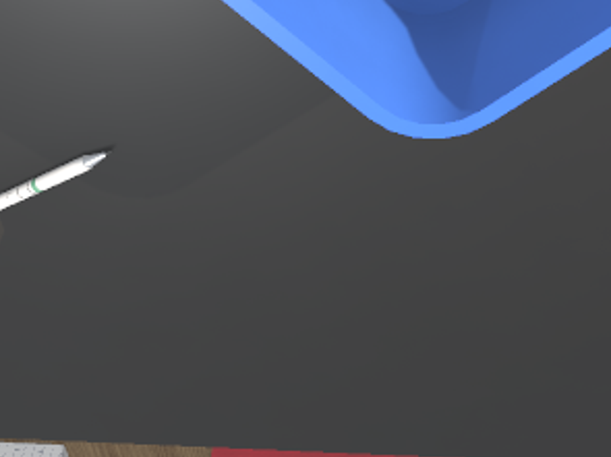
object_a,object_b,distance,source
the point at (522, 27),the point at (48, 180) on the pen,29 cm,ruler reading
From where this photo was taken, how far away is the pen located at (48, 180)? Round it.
It's 49 cm away.
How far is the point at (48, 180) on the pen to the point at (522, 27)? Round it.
That's given as 29 cm.
